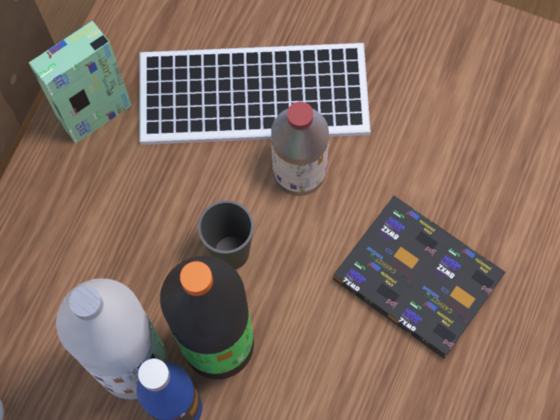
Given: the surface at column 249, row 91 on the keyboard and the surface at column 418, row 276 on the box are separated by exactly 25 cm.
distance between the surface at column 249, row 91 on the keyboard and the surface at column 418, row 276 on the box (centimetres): 25
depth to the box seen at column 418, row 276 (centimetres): 99
